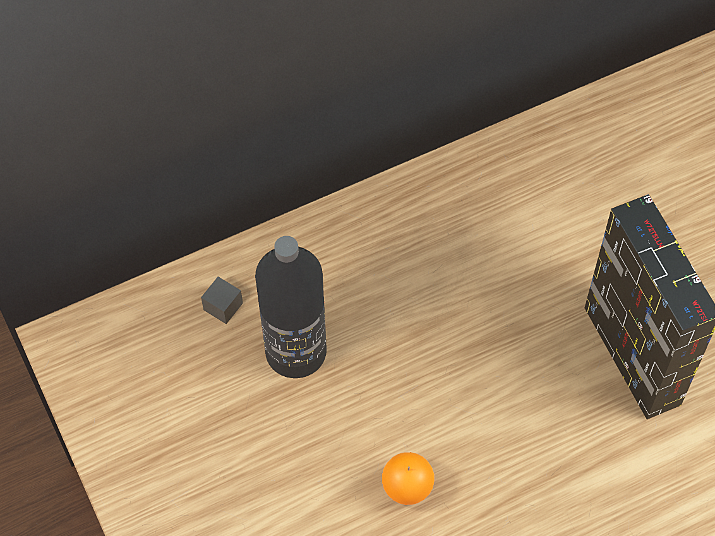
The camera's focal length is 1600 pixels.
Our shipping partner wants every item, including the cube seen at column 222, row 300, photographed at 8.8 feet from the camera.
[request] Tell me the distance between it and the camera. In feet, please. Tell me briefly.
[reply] Depth: 7.5 feet.
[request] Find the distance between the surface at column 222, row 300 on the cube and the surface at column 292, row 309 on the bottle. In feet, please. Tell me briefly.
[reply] Around 0.8 feet, point to point.
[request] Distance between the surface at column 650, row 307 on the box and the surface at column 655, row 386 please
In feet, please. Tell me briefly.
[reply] Straight line: 0.5 feet.
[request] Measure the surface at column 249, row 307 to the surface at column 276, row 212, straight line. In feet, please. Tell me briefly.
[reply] approx 1.1 feet
